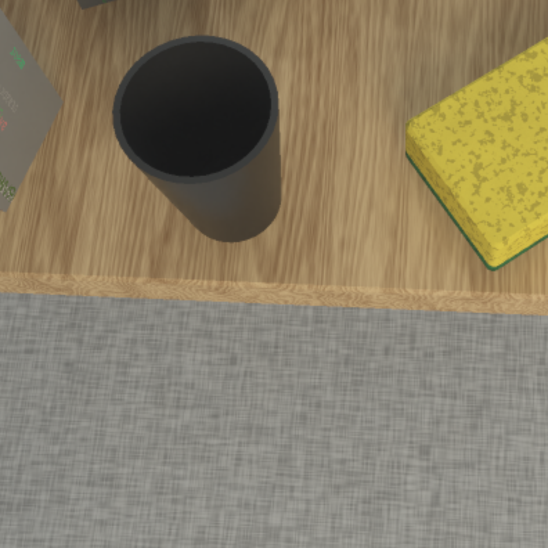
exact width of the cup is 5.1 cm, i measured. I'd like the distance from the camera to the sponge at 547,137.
38.2 cm
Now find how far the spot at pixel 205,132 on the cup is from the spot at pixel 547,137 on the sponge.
12.6 cm
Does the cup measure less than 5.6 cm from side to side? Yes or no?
yes
